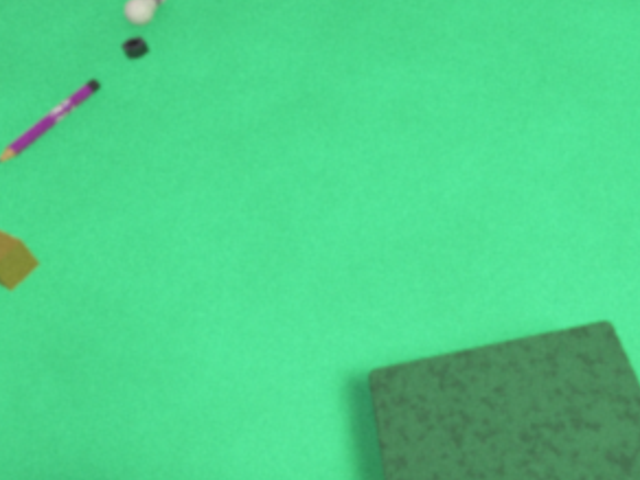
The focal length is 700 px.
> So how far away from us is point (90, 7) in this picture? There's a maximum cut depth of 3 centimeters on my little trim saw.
~57.4 centimeters
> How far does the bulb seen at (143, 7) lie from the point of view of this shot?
~52.5 centimeters
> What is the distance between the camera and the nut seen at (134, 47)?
~50.4 centimeters
